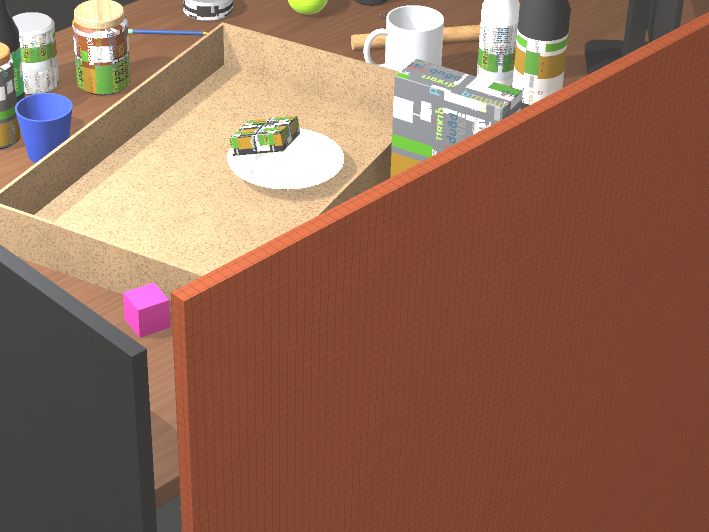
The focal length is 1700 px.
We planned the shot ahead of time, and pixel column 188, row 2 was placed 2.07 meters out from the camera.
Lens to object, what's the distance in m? The stated value is 2.07 meters.
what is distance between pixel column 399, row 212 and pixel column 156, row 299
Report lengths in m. Straight line: 0.31 meters.
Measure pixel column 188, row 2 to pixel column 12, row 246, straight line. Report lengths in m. Straight line: 0.53 meters.
